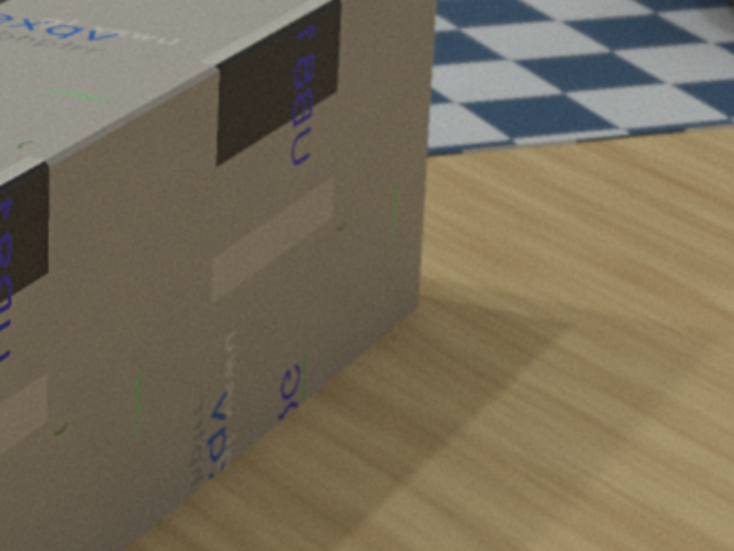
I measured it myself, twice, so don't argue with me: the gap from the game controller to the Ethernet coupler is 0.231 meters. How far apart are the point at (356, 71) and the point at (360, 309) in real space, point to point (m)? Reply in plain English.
Going straight from the point at (356, 71) to the point at (360, 309) covers 0.046 meters.
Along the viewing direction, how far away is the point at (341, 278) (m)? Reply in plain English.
The point at (341, 278) is at a depth of 0.516 meters.
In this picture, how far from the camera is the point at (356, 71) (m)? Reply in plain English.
Relative to the camera, the point at (356, 71) sits at a depth of 0.505 meters.
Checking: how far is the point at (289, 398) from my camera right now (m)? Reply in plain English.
The point at (289, 398) is at a depth of 0.504 meters.
